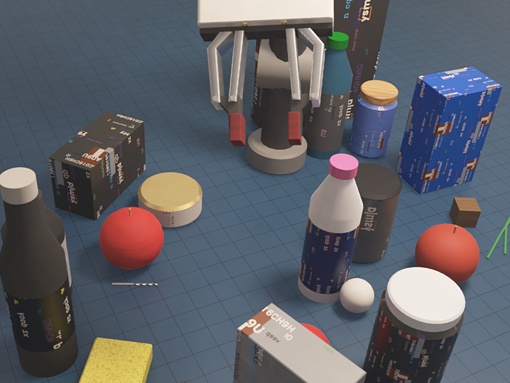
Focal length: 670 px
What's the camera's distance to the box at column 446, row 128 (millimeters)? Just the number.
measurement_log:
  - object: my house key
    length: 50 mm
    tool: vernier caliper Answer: 914
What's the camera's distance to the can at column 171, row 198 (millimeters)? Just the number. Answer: 872
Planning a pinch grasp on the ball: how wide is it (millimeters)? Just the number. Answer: 39
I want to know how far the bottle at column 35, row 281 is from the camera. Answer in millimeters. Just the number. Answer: 600
